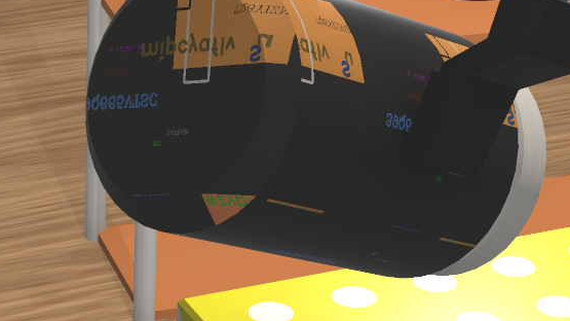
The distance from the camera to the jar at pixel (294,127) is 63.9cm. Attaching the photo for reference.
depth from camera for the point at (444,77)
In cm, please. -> 66.6
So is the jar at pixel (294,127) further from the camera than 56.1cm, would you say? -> yes
